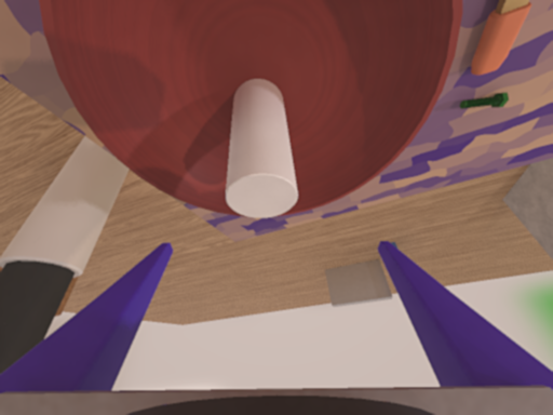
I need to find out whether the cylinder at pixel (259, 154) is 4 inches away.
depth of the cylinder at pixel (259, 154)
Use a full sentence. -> Relative to the camera, the cylinder at pixel (259, 154) sits at a depth of 3.7 inches.
